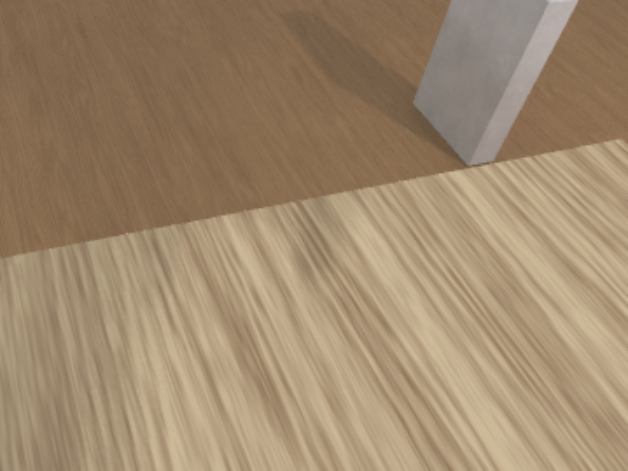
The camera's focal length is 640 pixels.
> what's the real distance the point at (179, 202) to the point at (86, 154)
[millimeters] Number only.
268
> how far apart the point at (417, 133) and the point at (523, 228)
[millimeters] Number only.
1464
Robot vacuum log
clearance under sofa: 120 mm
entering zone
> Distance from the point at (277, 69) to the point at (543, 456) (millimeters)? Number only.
1725
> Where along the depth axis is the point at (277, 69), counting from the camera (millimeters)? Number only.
1875
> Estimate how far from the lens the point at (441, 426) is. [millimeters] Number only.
257
